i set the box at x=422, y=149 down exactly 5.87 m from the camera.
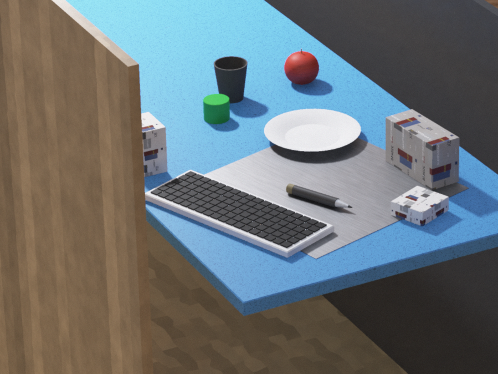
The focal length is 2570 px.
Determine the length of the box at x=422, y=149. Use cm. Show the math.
Depth ≈ 587.0 cm (given)
Opposite edges: (386, 127), (458, 172)
Size in pixels = √((458 - 386)² + (172 - 127)²) = 85 px
Real size = depth · size in pixels / focal length = 587.0 · 85 / 2570 = 19.4 cm
